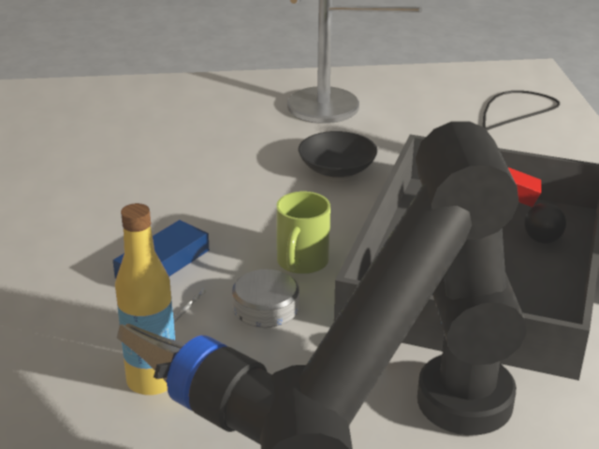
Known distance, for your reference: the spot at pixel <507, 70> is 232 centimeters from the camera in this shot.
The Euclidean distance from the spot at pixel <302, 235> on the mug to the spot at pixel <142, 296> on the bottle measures 37 centimeters.
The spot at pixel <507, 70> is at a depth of 232 centimeters.
